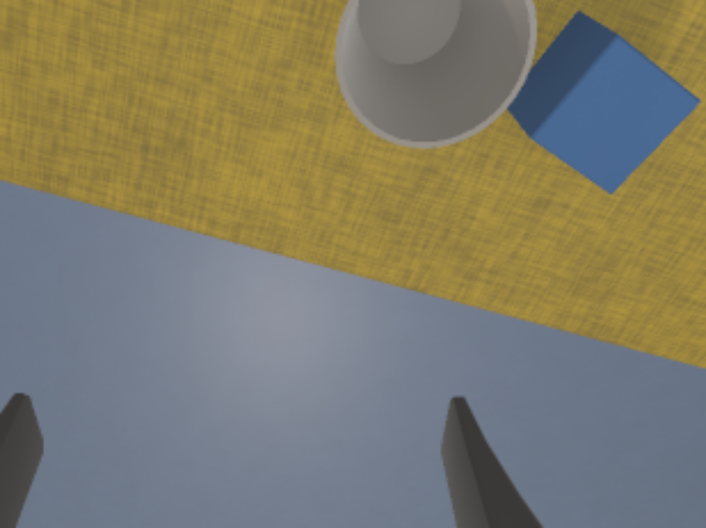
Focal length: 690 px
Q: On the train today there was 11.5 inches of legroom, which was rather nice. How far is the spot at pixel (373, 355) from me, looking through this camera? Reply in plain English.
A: Close to 55.4 inches.
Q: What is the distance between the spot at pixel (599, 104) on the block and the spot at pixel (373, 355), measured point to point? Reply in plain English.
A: Close to 42.2 inches.
